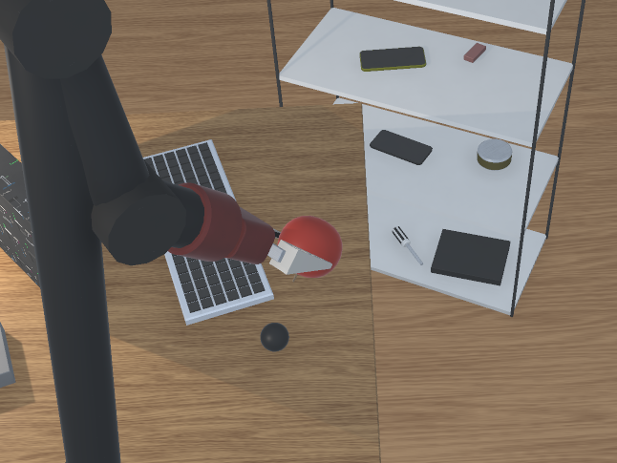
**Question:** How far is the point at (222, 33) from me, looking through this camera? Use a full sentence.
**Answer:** The z-distance from the camera to the point at (222, 33) is 133.4 inches.

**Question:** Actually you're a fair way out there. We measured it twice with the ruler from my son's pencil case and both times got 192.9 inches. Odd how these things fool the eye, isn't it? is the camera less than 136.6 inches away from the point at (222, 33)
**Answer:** No

